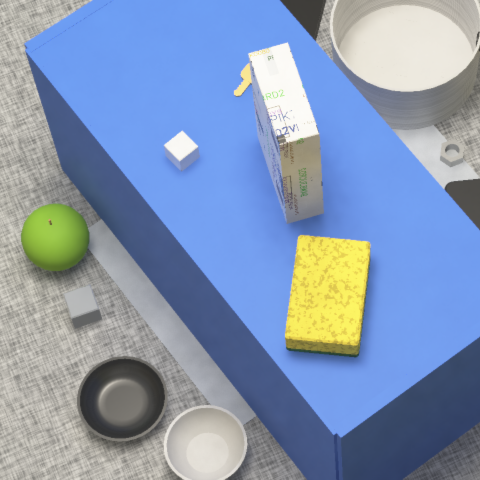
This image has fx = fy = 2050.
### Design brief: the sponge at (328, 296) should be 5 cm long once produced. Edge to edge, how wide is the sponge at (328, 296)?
7 cm

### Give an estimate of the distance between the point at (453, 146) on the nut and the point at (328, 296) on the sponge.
They're about 44 cm apart.

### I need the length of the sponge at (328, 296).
11 cm, roughly.

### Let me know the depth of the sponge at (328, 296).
About 192 cm.

